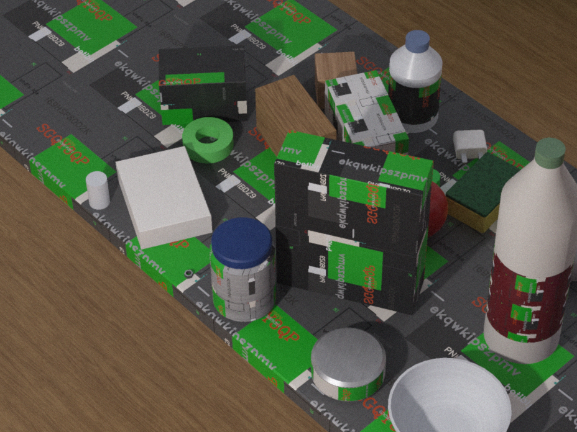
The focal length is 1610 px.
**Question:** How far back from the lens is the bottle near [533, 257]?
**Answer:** about 1.72 meters

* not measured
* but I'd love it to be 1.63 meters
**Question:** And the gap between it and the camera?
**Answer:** about 1.72 meters

